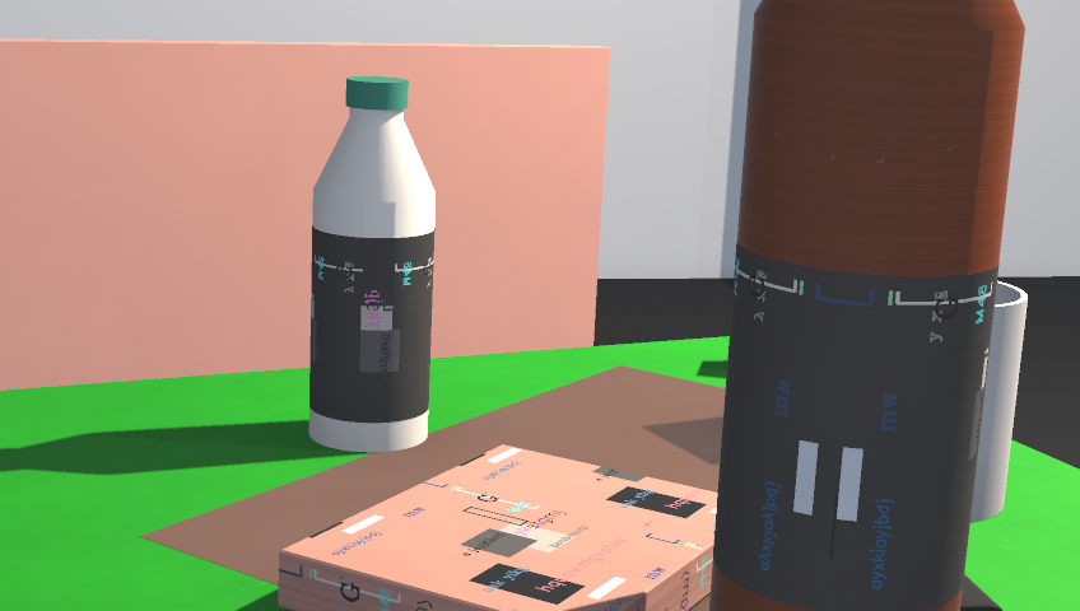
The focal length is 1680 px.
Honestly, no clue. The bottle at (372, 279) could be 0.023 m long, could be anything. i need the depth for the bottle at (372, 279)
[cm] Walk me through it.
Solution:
Actual size: about 18.2 cm
Endpoints: (369, 451), (376, 77)
Apparent size = sqrt((376 - 369)^2 + (451 - 77)^2) = 374 px
Depth = focal length * actual size / apparent size = 1680 * 18.2 / 374 = 81.8 cm
